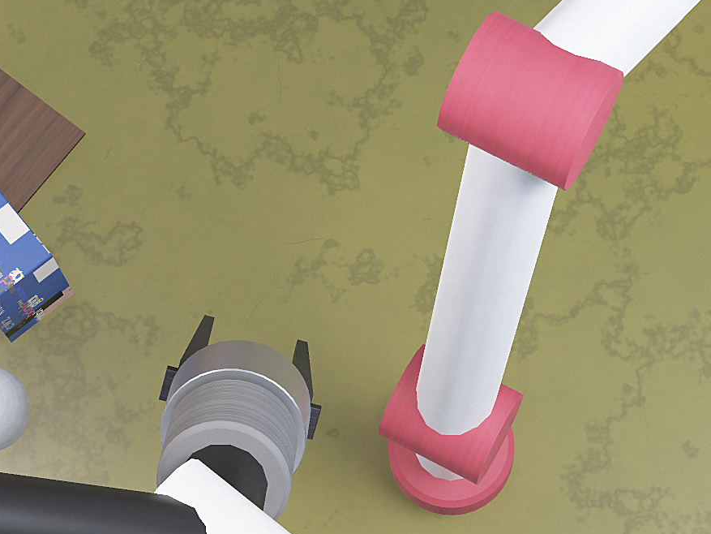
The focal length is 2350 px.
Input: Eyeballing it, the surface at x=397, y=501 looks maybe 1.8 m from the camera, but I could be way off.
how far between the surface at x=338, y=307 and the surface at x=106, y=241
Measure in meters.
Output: ~0.166 m
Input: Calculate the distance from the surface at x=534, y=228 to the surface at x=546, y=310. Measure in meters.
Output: ~0.397 m
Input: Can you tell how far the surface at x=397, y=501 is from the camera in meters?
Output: ~1.547 m
